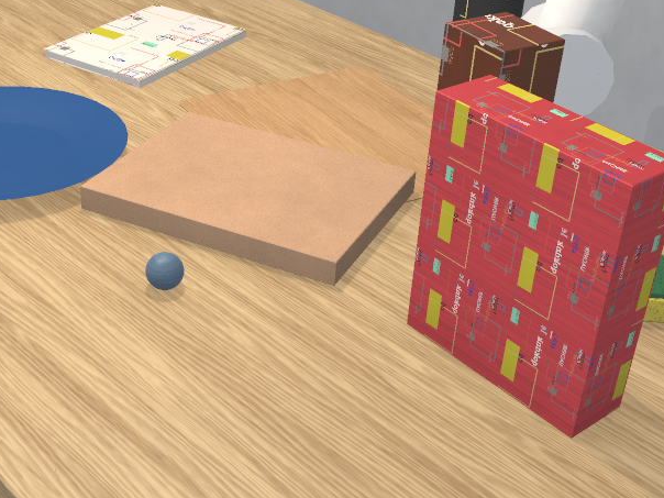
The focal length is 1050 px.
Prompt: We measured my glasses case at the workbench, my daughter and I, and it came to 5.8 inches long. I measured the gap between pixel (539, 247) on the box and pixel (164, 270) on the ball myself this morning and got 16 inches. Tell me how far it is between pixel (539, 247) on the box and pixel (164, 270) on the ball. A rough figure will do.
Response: 16 inches.

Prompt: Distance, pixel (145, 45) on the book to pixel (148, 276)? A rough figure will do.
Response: Around 27 inches.

